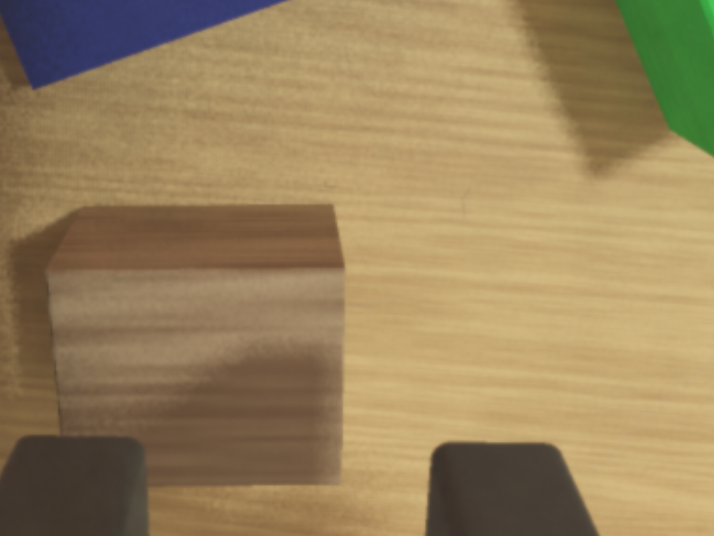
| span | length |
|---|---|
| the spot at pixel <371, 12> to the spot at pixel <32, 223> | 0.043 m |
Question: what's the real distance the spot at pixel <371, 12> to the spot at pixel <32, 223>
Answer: 0.043 m.

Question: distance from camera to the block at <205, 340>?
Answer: 0.099 m.

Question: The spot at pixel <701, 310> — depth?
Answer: 0.126 m.

